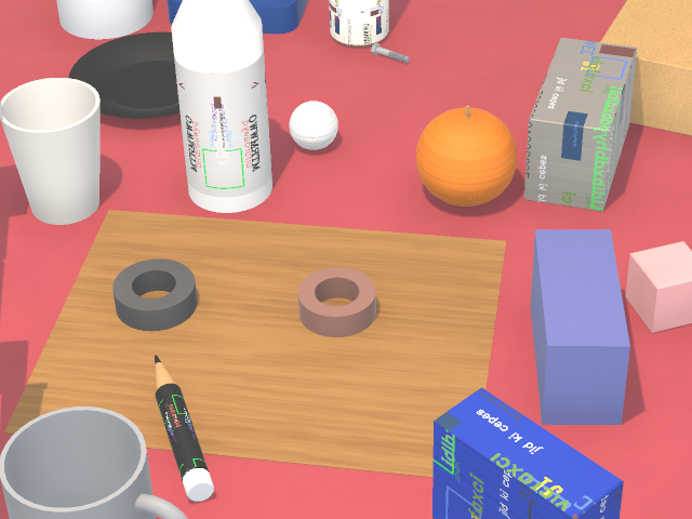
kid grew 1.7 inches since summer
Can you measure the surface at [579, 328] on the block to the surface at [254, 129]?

about 12.6 inches

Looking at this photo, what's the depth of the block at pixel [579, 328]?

about 39.9 inches

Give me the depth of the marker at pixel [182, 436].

about 40 inches

